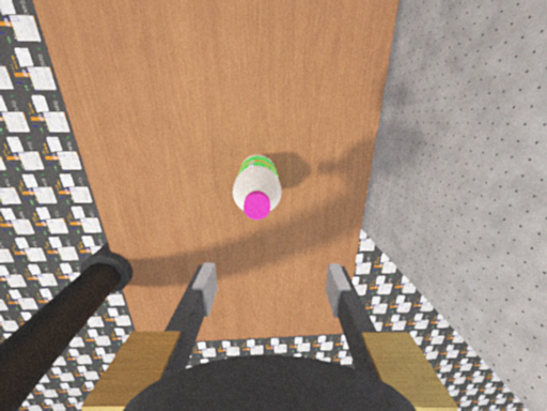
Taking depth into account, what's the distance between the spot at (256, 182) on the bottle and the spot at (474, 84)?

About 61.1 cm, straight-line.

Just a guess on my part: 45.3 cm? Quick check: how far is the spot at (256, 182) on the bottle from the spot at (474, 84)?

61.1 cm or so.

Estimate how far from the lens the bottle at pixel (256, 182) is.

Roughly 25.9 cm from the viewpoint.

